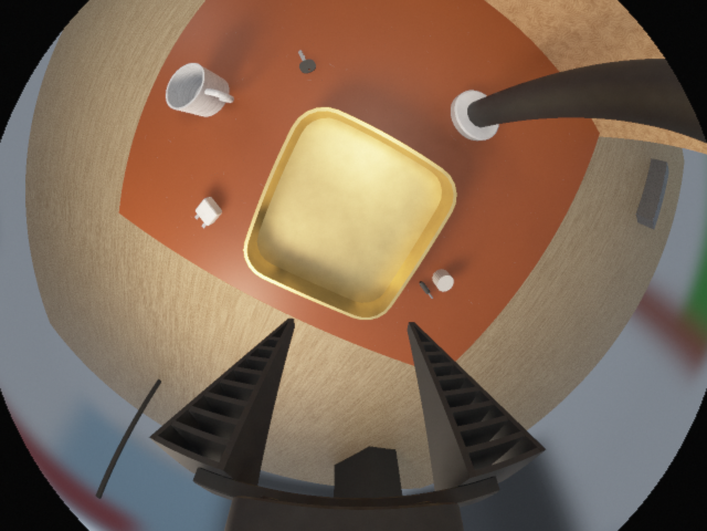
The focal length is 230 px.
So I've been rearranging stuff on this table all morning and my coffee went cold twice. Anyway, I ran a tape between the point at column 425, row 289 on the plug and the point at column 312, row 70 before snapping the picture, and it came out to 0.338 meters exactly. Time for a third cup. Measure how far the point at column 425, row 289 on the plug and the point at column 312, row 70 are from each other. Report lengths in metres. 0.338 meters.
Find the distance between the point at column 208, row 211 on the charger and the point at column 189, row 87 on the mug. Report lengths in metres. 0.181 meters.
